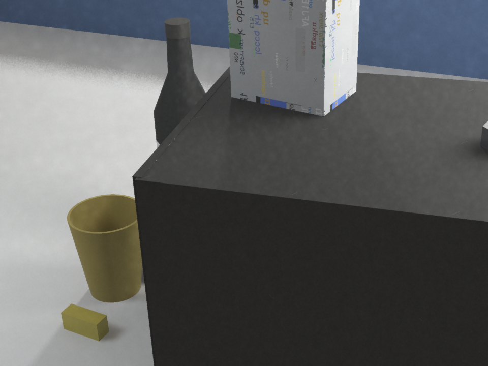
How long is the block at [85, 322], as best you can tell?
approx. 57 mm
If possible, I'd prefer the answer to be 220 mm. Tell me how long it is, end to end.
approx. 57 mm
